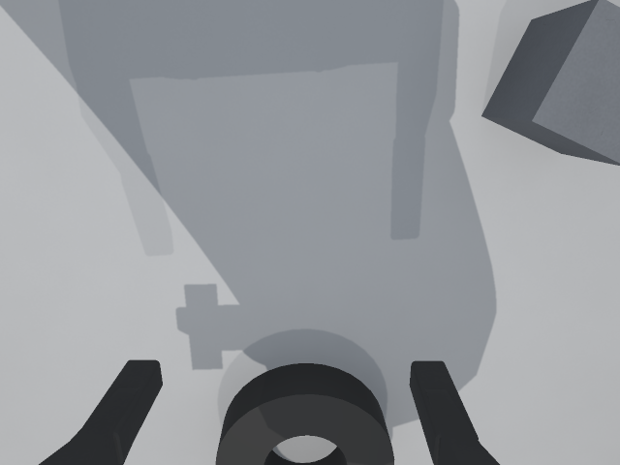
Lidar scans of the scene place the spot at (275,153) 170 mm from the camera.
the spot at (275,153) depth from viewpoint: 170 mm
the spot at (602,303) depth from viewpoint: 196 mm
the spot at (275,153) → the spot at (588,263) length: 144 mm
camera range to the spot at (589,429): 217 mm
